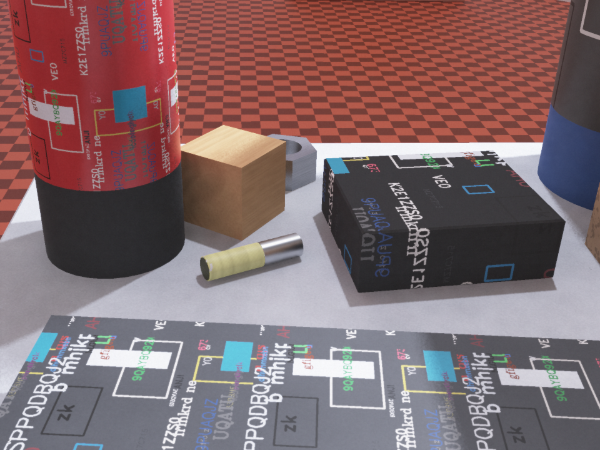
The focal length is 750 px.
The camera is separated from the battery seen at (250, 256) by 12.2 inches.
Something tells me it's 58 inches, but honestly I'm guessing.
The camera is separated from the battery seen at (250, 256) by 12.2 inches.
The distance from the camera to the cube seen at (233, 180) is 12.8 inches.
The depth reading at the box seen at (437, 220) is 11.8 inches.
